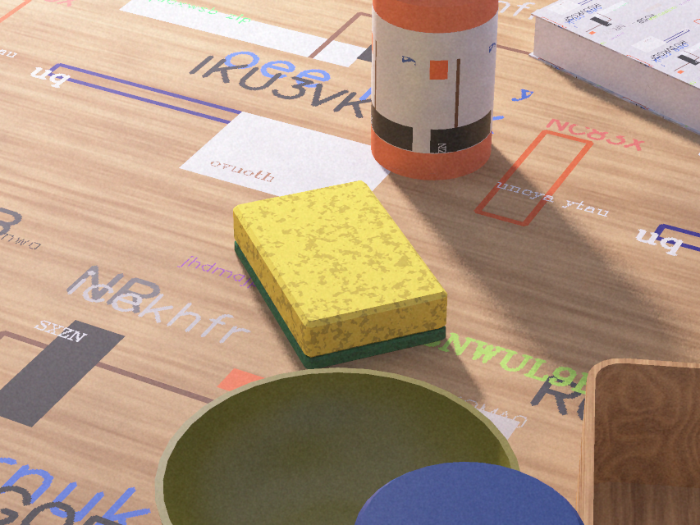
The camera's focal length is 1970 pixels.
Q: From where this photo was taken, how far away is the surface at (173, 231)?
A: 91.3 centimetres
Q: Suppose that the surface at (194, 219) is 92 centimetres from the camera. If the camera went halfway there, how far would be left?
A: 46 centimetres
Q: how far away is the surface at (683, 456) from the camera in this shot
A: 75.1 centimetres
